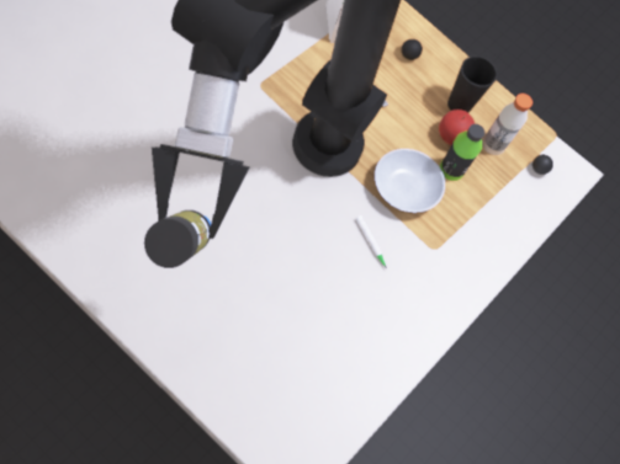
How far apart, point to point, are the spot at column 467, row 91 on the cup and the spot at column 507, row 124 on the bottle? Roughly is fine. 4 inches
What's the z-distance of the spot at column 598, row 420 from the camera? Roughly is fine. 86 inches
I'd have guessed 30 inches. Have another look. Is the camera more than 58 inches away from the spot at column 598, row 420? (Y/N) Y
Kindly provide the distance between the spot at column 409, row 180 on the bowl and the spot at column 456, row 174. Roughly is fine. 3 inches
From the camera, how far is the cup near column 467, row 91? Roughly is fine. 66 inches
